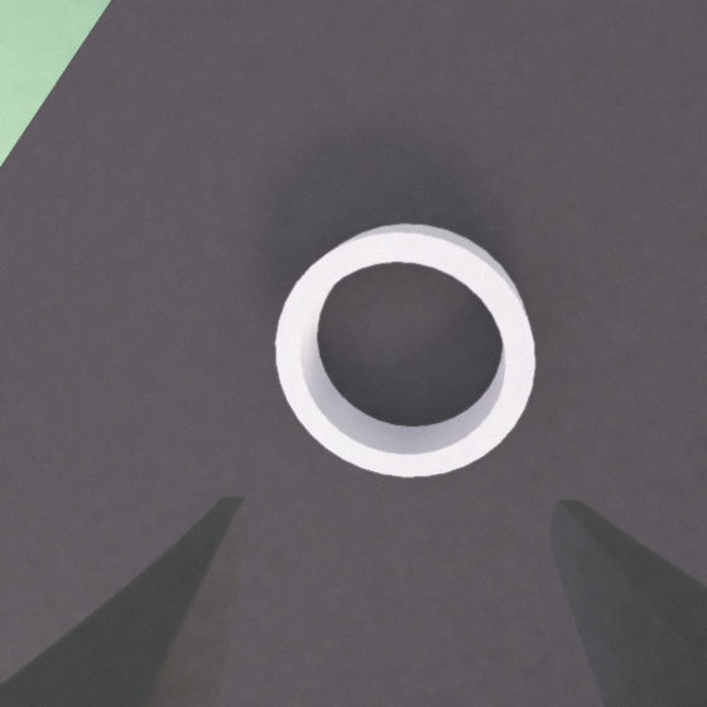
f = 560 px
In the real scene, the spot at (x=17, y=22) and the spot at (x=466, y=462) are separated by 114.8 centimetres, point to point.
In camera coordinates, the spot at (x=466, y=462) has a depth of 21.4 centimetres.
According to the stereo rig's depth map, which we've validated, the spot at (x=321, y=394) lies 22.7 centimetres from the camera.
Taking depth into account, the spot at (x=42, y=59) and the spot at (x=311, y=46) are 102 centimetres apart.
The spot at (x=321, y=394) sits 22.7 centimetres from the camera.
